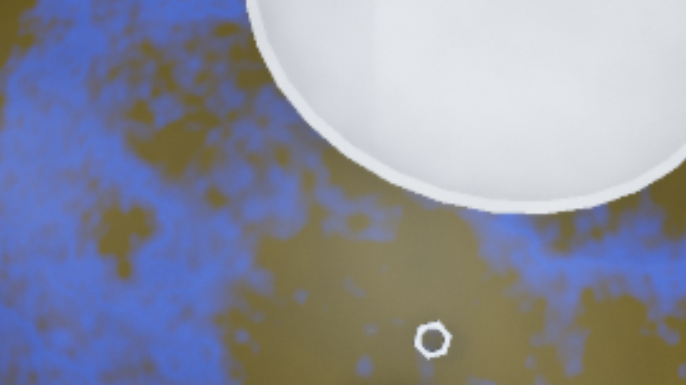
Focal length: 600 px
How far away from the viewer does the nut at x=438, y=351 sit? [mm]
164 mm
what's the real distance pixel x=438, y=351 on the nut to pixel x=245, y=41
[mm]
115 mm
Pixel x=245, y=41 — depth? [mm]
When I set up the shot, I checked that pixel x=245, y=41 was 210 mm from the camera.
210 mm
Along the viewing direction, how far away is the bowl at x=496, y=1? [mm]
201 mm
